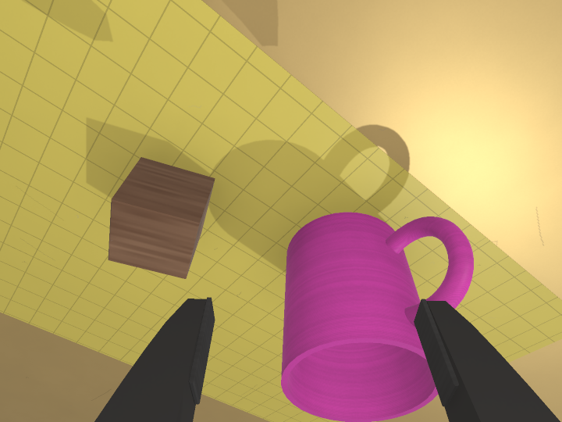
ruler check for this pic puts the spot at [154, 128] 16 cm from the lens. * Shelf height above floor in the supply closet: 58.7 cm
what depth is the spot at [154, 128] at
16 cm.
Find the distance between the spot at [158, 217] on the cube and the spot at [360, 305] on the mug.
8.4 cm.
